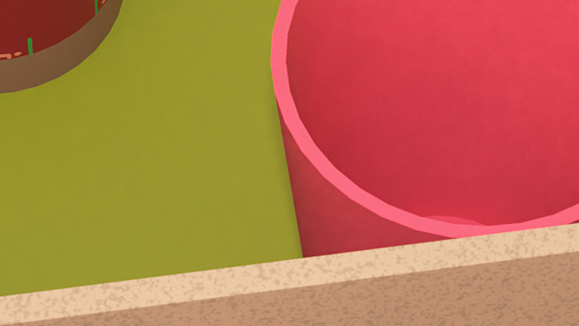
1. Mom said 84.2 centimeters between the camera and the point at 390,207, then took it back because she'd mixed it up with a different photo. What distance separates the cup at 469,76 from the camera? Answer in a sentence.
The camera is separated from the cup at 469,76 by 74.7 centimeters.
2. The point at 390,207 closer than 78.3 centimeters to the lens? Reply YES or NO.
YES.
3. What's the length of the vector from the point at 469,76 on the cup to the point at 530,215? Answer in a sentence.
From the point at 469,76 on the cup to the point at 530,215 it is 4.4 centimeters.
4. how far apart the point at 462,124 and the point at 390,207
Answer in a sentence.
In the real scene, the point at 462,124 and the point at 390,207 are separated by 10 centimeters, point to point.
